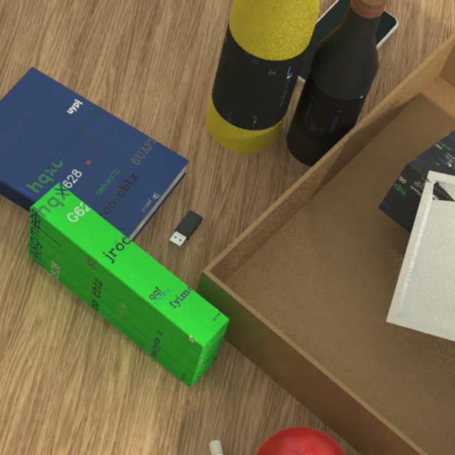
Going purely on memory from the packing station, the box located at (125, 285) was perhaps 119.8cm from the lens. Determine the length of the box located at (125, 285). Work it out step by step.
Depth: about 111.0 cm
Edges: (30, 207), (215, 358)
Apparent span = sqrt((215 - 30)^2 + (358 - 207)^2) = 239 px
Focal length: about 1280 px
Physical span = depth * apparent span / focal length = 111.0 * 239 / 1280 = 20.7 cm
